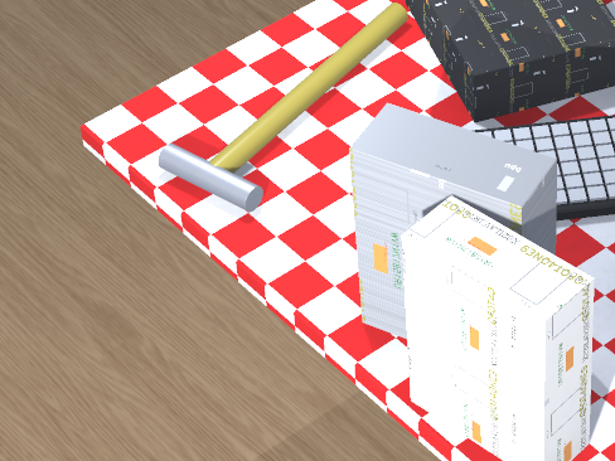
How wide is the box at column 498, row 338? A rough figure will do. approx. 0.2 m
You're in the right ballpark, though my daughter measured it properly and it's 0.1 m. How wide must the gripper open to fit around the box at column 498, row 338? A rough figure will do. 0.1 m
